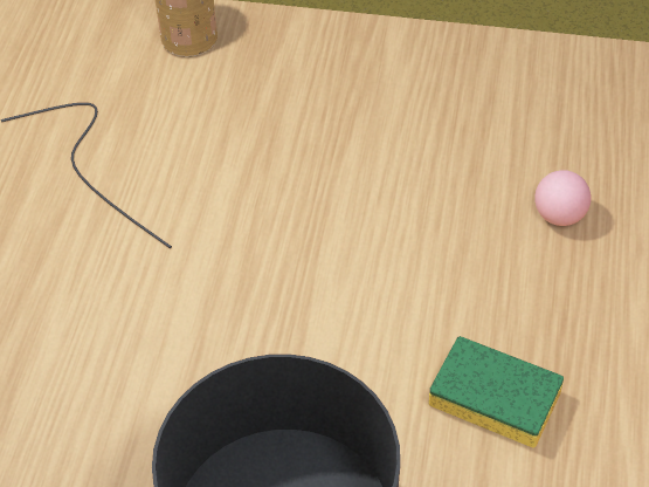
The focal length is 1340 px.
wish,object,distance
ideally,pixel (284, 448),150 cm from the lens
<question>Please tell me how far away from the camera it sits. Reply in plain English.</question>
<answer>That's 121.2 cm.</answer>
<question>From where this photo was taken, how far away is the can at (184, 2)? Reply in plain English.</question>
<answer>It's 148.6 cm away.</answer>
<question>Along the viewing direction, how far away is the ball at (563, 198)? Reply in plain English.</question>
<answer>I'd say 133.6 cm.</answer>
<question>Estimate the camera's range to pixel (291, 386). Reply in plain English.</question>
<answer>Looks like 117.4 cm.</answer>
